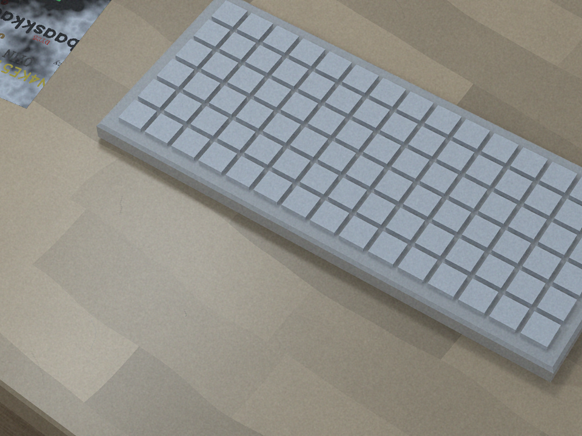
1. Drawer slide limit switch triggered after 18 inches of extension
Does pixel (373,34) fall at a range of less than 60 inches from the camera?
Yes.
